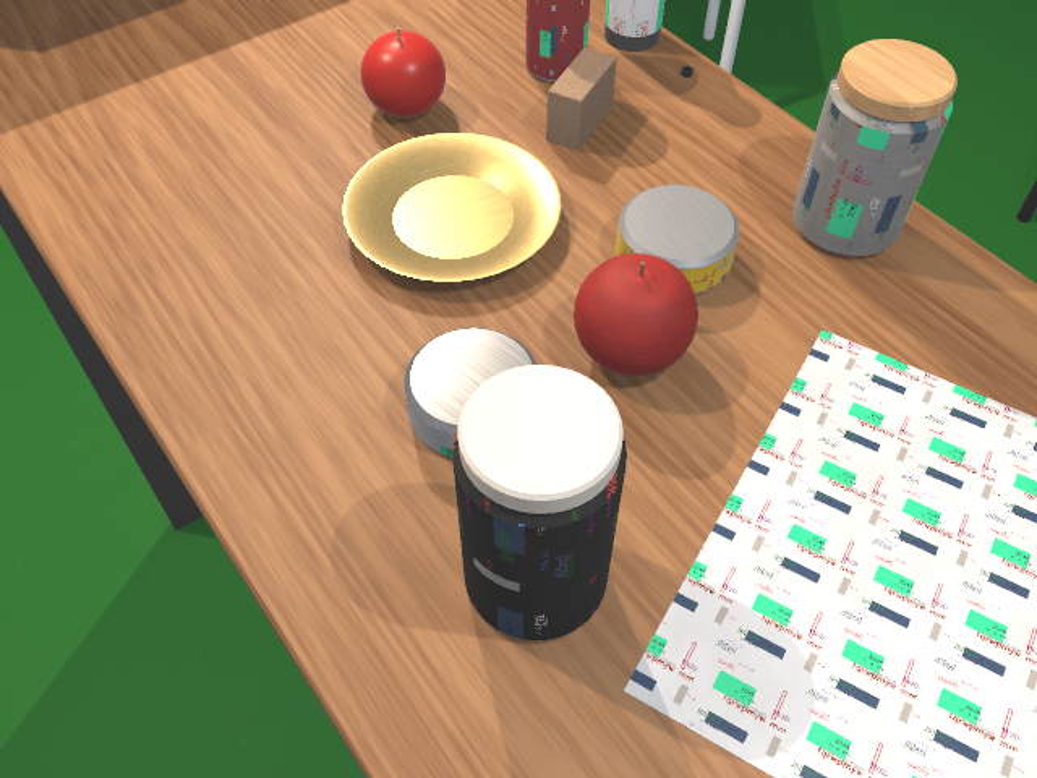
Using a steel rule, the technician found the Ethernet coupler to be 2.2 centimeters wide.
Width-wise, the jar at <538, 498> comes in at 7.5 centimeters.
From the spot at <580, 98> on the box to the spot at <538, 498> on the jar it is 43.2 centimeters.
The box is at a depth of 75.1 centimeters.
